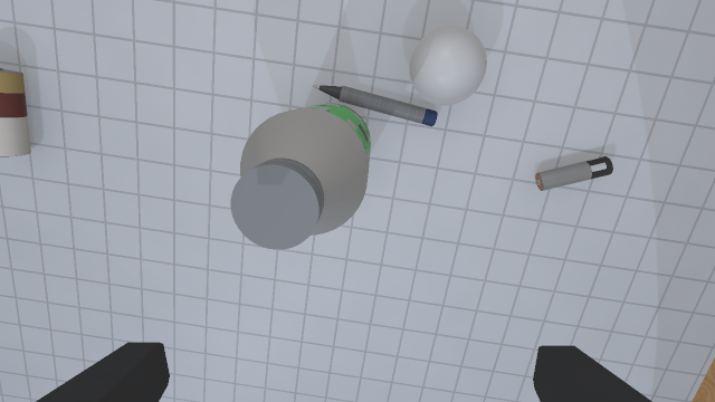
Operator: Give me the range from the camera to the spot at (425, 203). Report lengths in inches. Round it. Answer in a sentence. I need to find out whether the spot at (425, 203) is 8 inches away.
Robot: The depth is 12 inches.
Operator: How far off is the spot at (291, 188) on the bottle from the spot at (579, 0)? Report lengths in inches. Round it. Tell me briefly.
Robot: 10 inches
